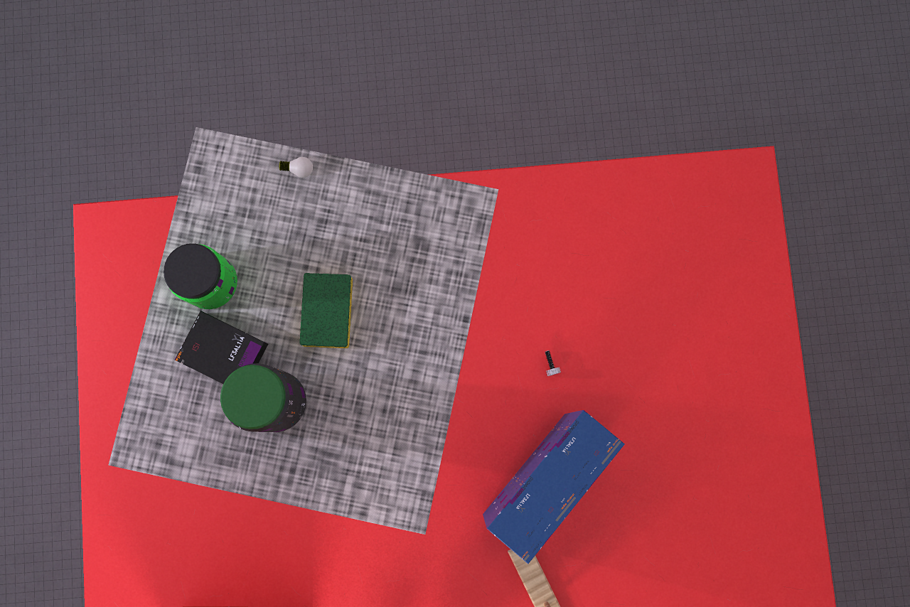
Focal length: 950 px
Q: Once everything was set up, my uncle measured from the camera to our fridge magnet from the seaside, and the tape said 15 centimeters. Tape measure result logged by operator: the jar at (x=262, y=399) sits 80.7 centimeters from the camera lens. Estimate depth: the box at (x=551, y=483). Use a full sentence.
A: The z-distance from the camera to the box at (x=551, y=483) is 76.2 centimeters.
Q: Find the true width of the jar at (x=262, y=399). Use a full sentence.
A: For the jar at (x=262, y=399), the width is 5.7 centimeters.
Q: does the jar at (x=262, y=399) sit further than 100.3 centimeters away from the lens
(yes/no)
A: No
